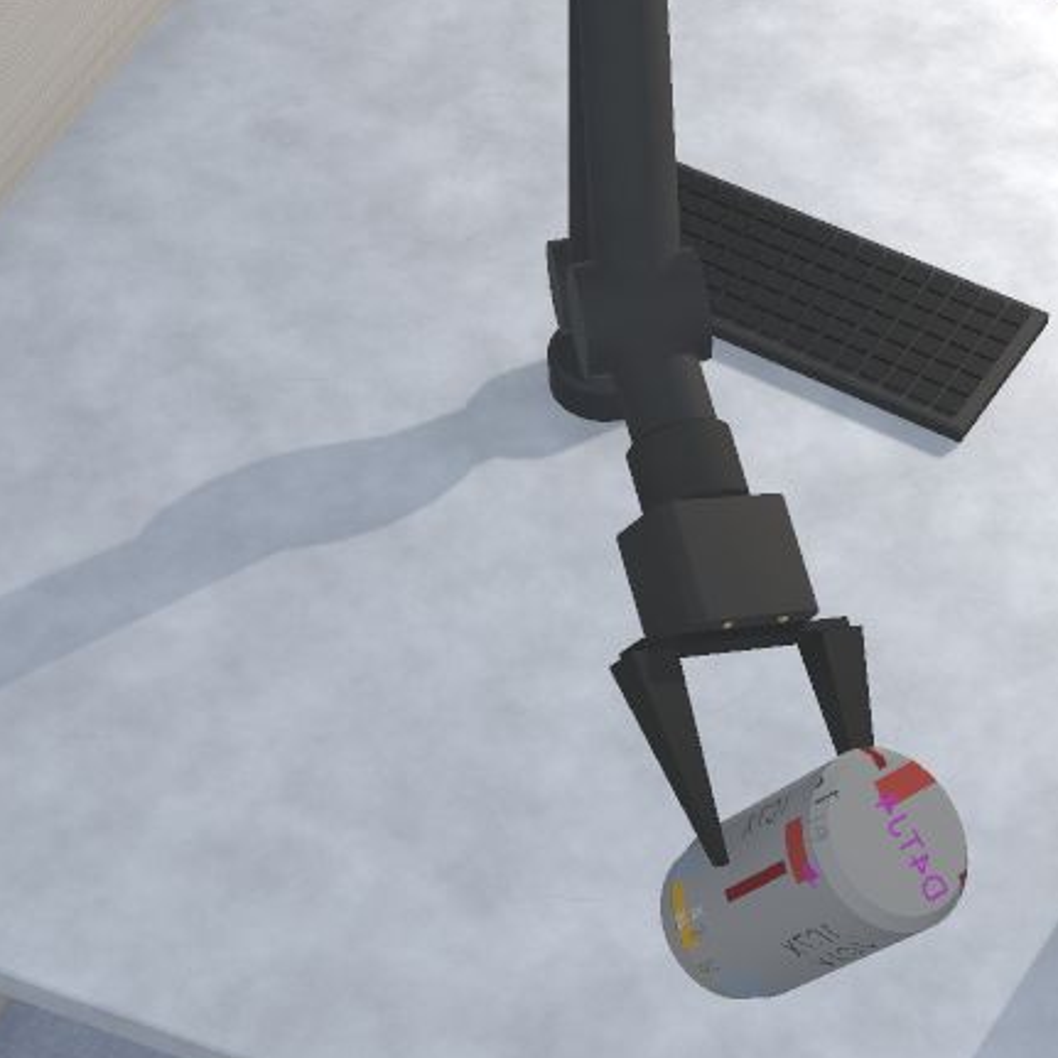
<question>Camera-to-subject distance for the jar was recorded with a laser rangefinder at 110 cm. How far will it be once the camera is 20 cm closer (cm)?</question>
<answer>90</answer>
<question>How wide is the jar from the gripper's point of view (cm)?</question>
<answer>8.3</answer>
